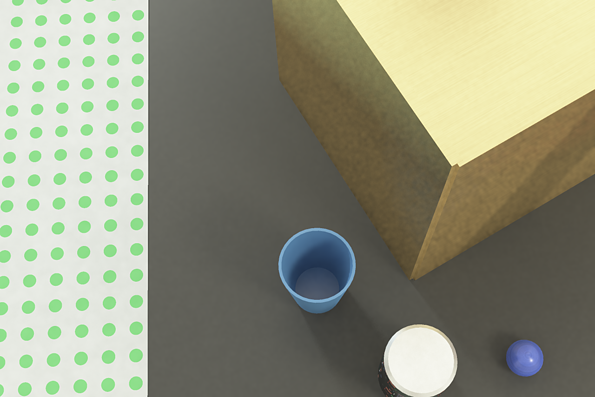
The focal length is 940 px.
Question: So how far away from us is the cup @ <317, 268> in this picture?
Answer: The depth is 42.8 inches.

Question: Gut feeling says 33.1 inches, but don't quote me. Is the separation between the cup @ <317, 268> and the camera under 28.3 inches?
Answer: no

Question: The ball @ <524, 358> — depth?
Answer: It's 39.9 inches away.

